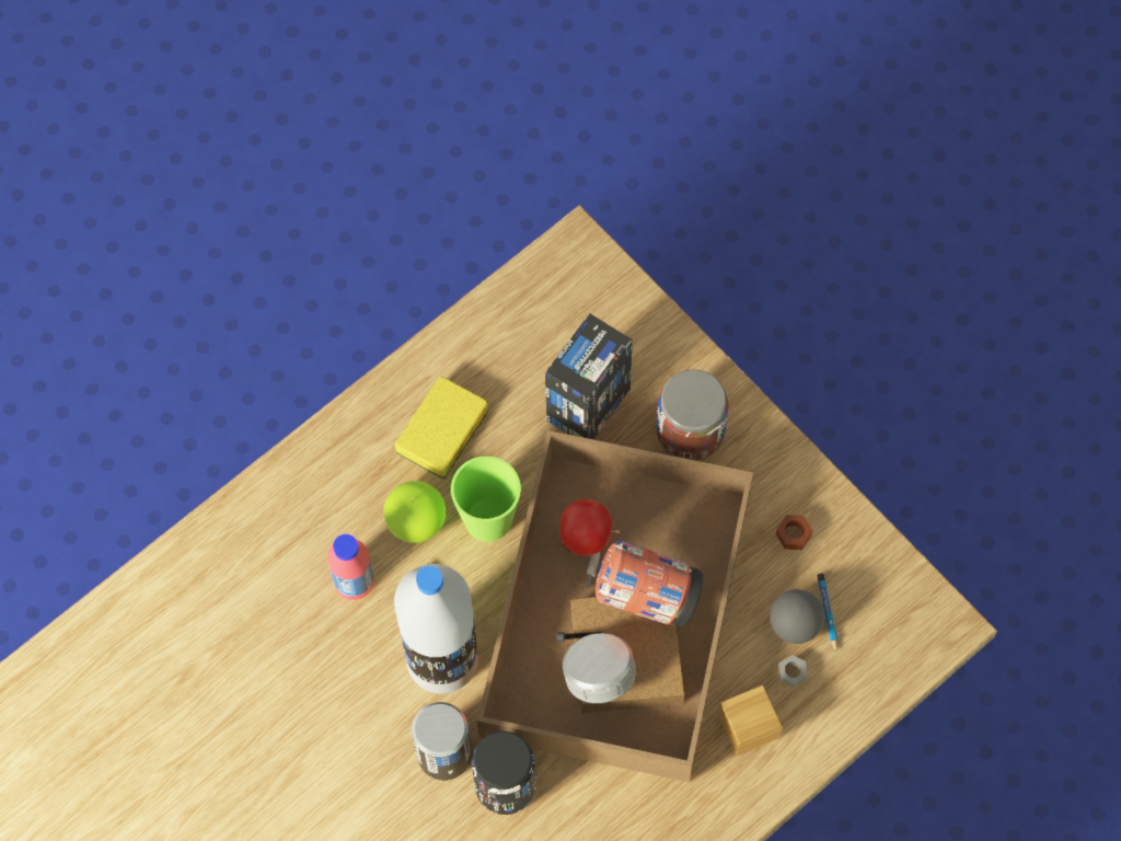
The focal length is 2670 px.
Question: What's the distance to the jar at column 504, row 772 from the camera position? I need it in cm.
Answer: 309 cm.

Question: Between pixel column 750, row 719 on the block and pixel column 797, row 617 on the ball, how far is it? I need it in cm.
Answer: 14 cm.

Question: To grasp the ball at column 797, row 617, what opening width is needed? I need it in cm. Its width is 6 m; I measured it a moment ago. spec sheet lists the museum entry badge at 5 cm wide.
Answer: Roughly 6 cm. The 6 m figure must have the wrong number or unit.

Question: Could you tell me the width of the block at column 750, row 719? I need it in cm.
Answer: 6 cm.

